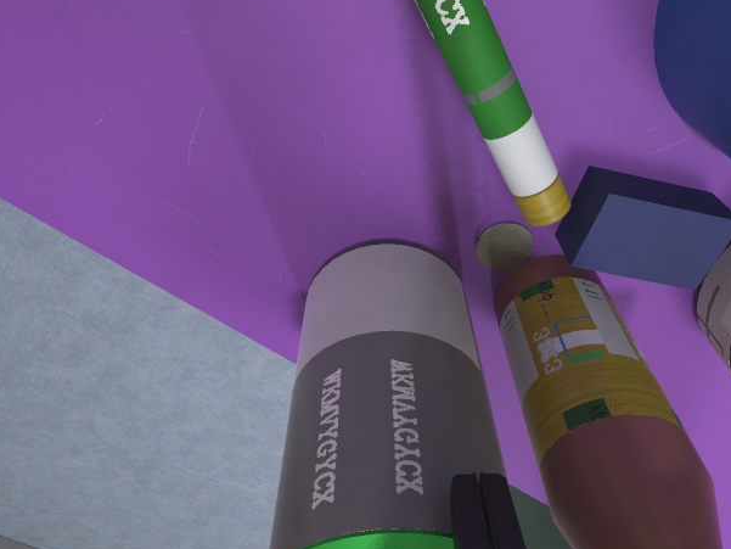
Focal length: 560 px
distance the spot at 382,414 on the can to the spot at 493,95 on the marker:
10 centimetres
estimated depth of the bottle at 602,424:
15 centimetres
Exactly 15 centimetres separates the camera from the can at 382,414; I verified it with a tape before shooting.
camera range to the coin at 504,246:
22 centimetres
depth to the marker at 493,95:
17 centimetres
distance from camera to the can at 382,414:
15 centimetres
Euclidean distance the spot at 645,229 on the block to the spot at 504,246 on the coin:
5 centimetres
